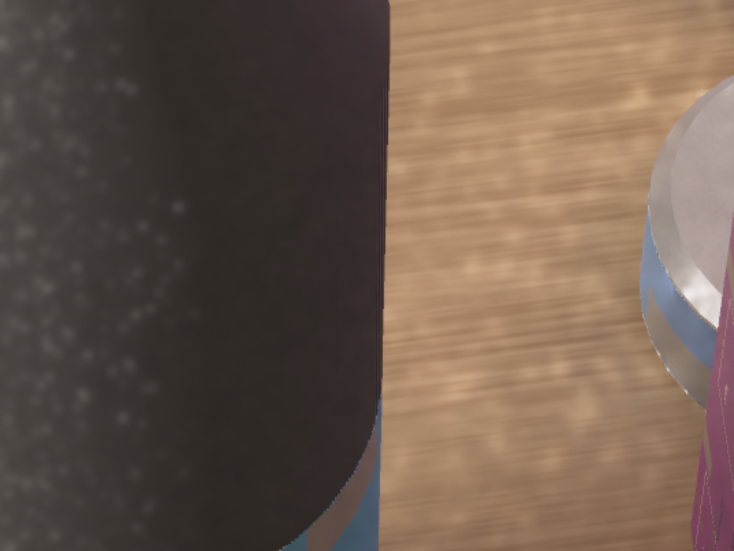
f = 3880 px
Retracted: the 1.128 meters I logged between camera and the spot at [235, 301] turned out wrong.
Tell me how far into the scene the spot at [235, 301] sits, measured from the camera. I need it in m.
About 0.513 meters

